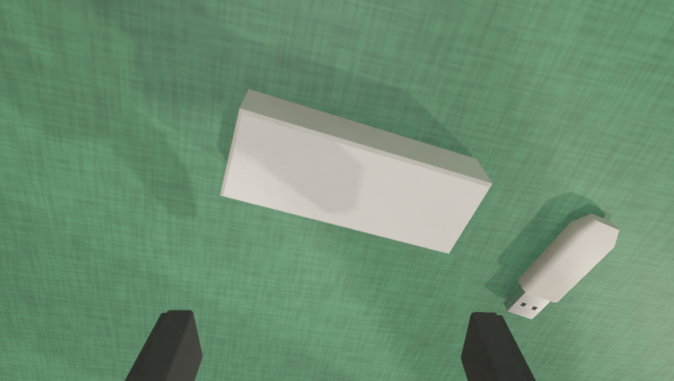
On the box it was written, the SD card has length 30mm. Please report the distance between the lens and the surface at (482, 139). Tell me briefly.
It's roughly 129mm from the lens.
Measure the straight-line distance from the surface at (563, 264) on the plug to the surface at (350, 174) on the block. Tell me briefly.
Around 88mm, point to point.
